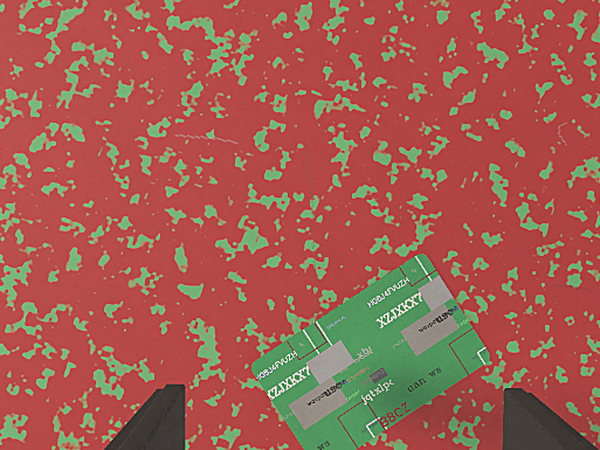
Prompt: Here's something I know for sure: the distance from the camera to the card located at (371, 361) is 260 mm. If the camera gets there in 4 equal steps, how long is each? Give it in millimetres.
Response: 65

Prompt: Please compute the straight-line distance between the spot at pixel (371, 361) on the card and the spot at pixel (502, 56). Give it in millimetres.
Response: 169

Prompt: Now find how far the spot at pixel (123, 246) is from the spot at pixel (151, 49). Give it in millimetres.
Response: 99

